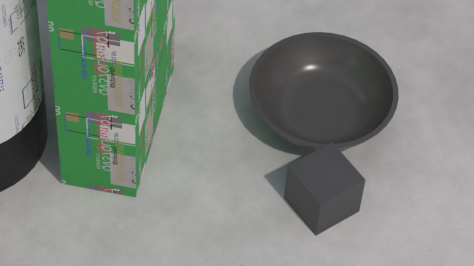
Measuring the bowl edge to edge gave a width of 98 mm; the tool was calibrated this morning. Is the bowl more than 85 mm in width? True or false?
True
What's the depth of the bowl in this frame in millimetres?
999
